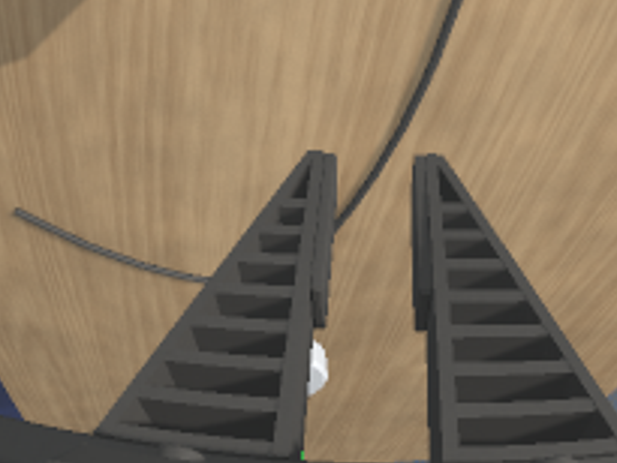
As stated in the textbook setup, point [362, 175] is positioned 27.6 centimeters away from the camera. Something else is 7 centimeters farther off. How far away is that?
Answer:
34.6 centimeters
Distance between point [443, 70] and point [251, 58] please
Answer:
roughly 7.2 centimeters
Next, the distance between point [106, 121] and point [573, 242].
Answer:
roughly 24.8 centimeters
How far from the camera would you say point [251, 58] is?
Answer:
roughly 22.2 centimeters
